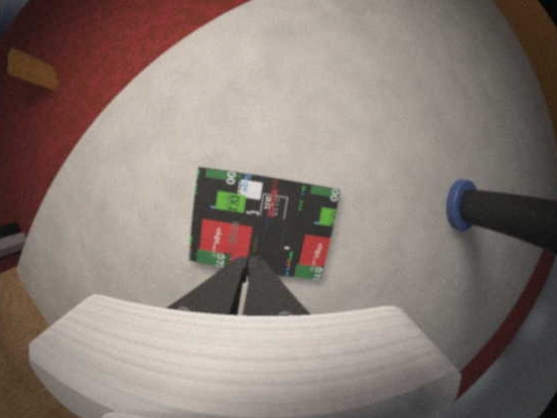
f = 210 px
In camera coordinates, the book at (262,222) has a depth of 10.1 inches.
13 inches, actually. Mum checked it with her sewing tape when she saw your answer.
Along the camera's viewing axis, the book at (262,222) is 13 inches out.
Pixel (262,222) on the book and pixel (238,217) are 1.5 inches apart.
